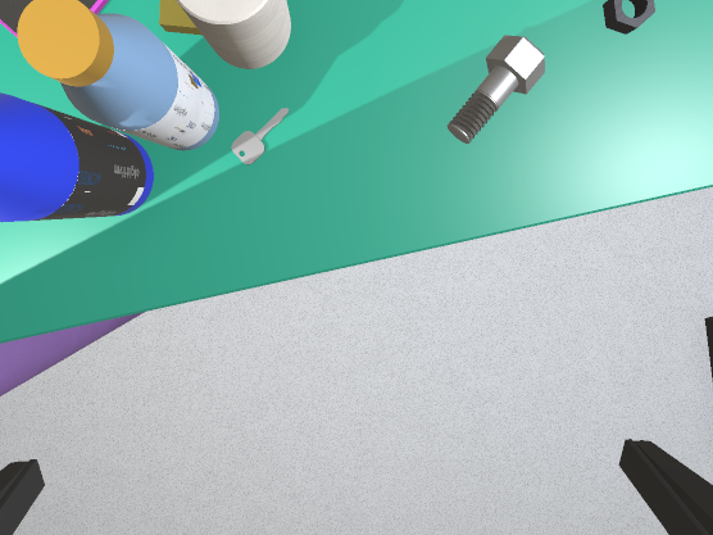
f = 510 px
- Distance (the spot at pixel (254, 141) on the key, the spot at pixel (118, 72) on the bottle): 0.14 meters
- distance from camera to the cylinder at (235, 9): 0.255 meters
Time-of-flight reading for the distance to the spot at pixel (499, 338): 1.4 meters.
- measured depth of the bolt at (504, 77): 0.344 meters
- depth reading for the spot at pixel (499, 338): 1.4 meters
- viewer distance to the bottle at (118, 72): 0.219 meters
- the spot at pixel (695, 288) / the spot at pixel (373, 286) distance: 0.873 meters
